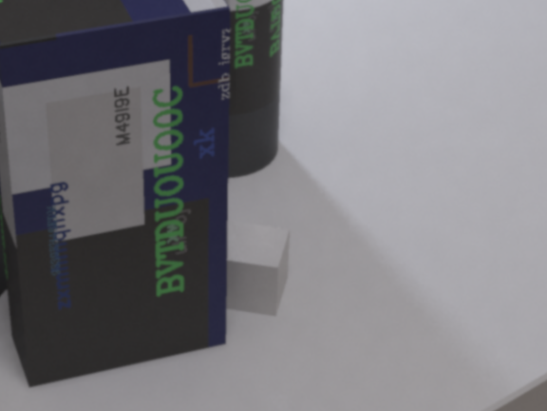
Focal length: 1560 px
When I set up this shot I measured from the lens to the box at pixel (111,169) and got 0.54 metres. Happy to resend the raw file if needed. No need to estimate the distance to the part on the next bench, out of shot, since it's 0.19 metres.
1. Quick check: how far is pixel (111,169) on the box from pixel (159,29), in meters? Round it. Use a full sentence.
Measured in 3D, the distance from pixel (111,169) on the box to pixel (159,29) is 0.06 metres.
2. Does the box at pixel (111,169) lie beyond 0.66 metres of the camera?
no
